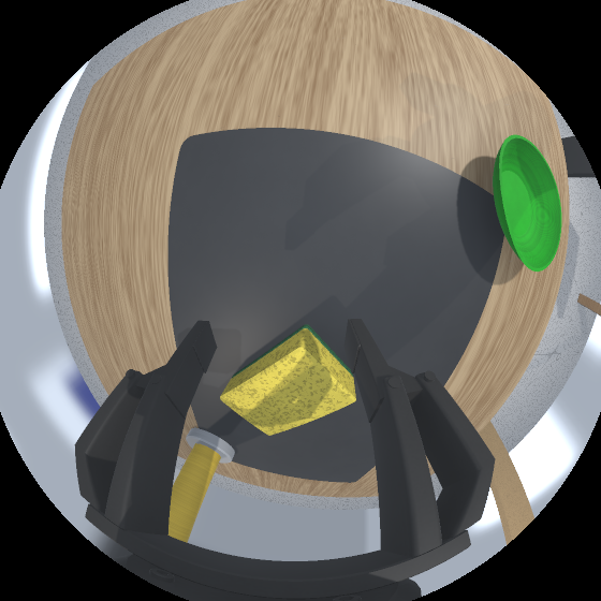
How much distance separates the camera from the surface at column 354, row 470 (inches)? Around 9.8 inches.
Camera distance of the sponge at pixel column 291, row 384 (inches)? Estimated at 5.4 inches.
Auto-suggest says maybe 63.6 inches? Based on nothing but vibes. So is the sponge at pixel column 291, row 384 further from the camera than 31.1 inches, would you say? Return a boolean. false
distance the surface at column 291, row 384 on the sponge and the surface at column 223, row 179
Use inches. 6.5 inches
